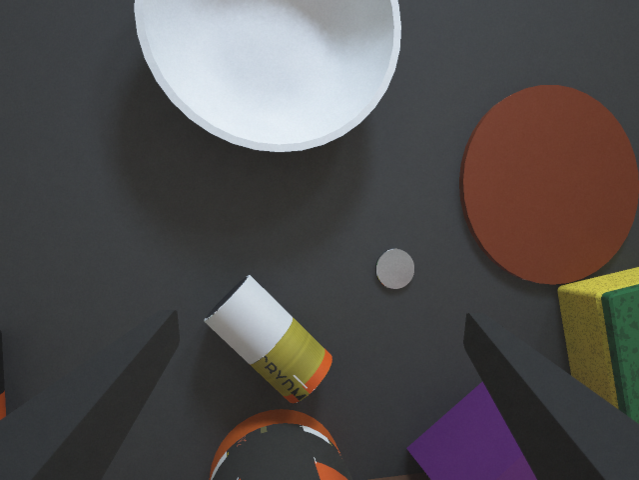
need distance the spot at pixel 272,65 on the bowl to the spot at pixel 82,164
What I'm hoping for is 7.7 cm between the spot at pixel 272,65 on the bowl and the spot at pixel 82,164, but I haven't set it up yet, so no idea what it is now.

9 cm

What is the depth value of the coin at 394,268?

20.1 cm

